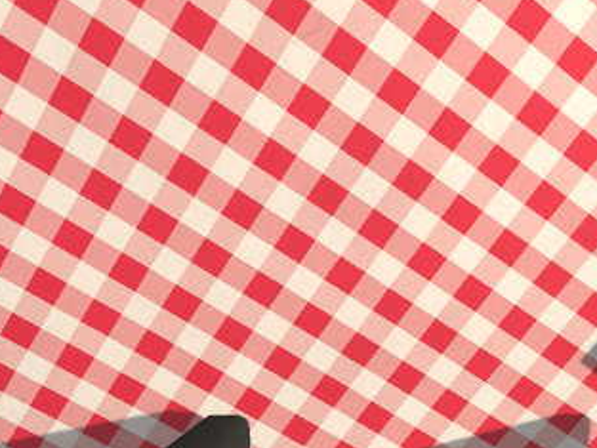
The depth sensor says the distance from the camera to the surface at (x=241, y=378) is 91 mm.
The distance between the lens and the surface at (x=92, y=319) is 91 mm.
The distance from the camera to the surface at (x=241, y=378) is 91 mm.
